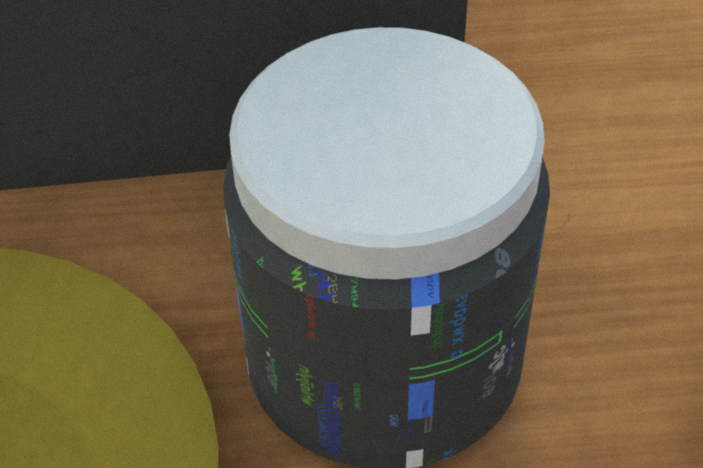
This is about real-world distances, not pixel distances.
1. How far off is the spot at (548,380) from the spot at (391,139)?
It comes to 10.9 centimetres.
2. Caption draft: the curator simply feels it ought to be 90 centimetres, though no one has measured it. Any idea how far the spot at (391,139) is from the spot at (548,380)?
They're about 10.9 centimetres apart.
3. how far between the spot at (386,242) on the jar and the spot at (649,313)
Around 13.9 centimetres.
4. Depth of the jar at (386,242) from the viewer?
Maybe 26.3 centimetres.
